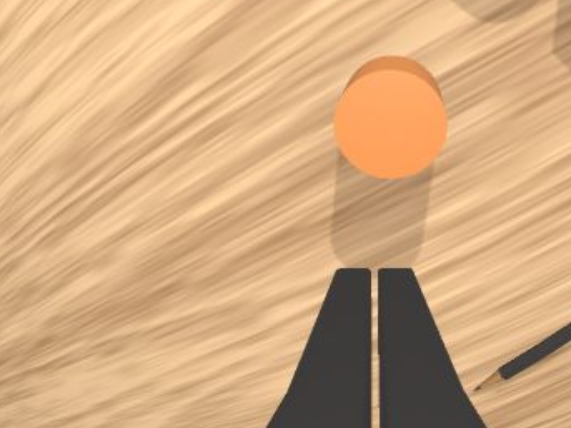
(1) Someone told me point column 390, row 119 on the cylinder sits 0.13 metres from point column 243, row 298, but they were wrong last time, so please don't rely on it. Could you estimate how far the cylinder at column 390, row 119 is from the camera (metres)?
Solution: 0.15 metres
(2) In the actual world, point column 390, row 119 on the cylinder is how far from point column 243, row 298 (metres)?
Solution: 0.115 metres
